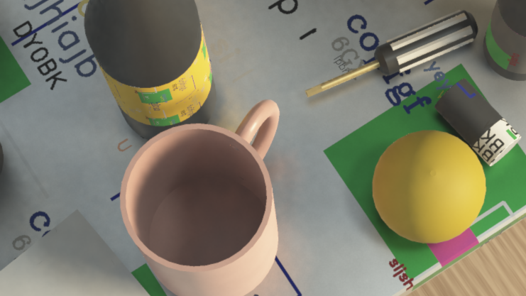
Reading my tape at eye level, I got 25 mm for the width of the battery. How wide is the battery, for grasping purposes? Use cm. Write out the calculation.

Physical span = 2.5 cm (given)
So the width is 2.5 cm.
